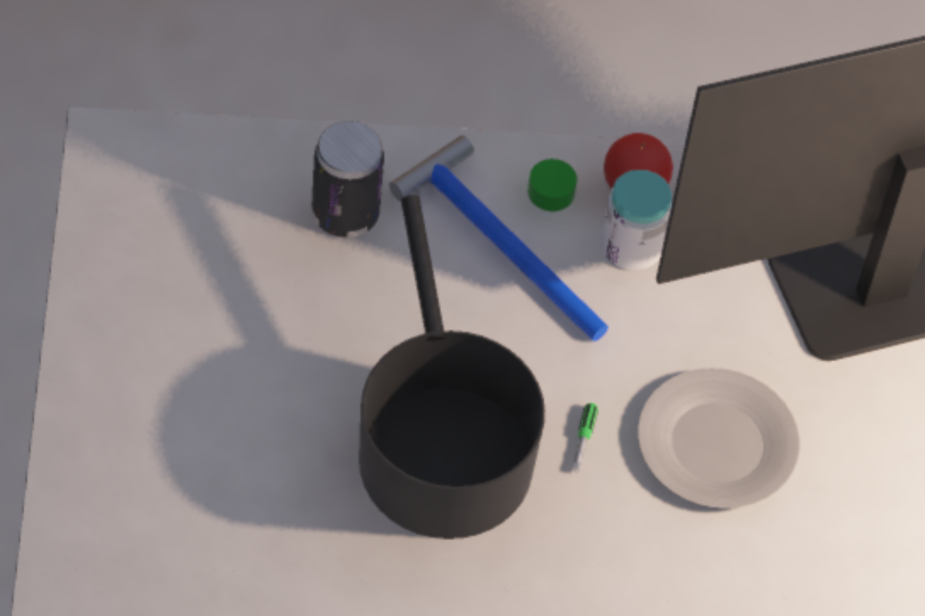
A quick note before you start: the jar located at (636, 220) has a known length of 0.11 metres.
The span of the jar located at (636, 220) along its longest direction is 0.11 metres.
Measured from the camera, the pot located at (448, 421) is 3.22 metres away.
